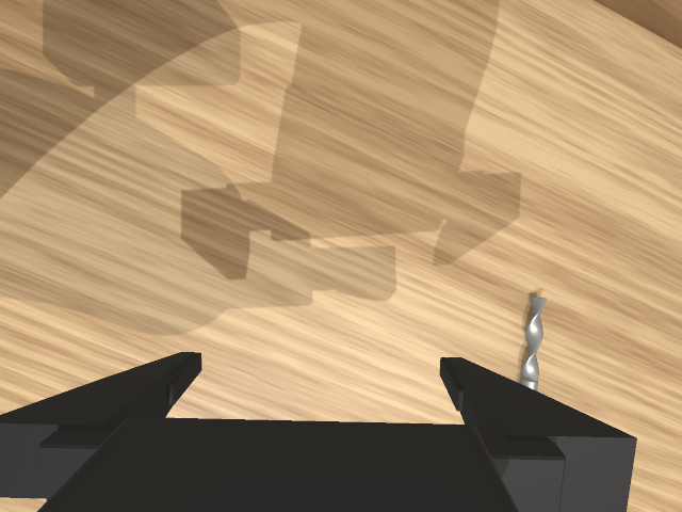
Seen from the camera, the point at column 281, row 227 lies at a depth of 197 mm.
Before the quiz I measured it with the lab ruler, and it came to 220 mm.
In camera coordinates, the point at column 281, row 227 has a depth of 220 mm.
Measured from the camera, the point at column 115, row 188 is 211 mm away.
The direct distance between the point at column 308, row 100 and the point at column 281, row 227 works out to 70 mm.
